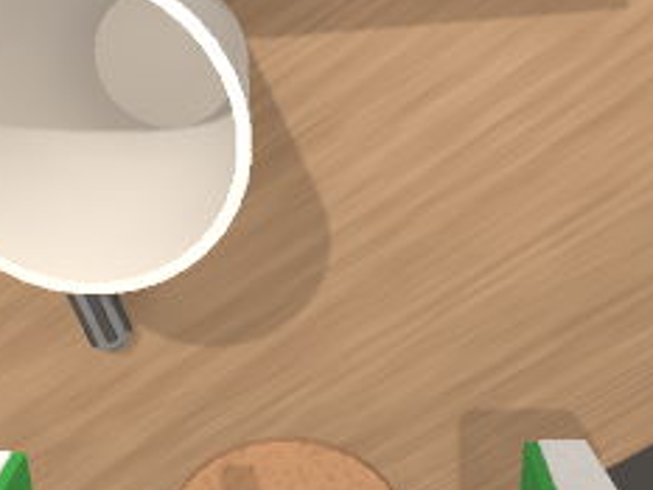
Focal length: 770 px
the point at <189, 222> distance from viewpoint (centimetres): 18.9
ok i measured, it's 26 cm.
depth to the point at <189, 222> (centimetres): 26
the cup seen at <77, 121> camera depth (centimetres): 31.8
